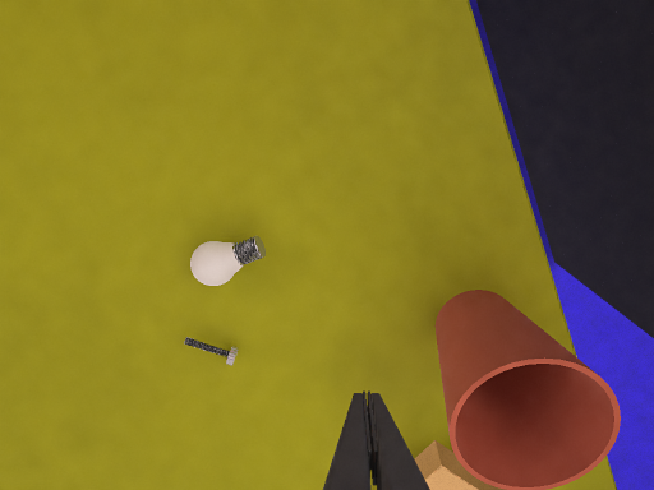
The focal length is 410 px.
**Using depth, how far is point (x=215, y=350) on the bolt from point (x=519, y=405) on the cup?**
22.1 centimeters

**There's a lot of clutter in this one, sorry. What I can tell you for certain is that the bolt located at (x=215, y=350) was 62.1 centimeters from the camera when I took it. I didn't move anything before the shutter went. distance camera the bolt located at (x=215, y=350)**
62.1 centimeters

